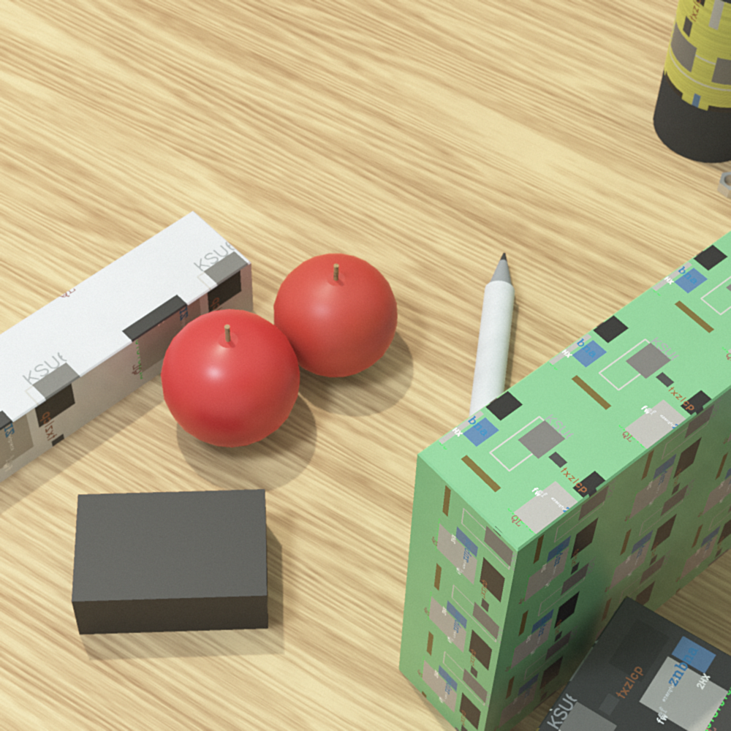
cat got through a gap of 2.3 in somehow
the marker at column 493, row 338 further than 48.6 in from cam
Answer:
no
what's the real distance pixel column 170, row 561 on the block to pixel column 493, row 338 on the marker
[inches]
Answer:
8.2 in
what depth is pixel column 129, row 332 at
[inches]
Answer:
32.9 in
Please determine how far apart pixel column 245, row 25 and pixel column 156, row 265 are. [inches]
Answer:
8.8 in
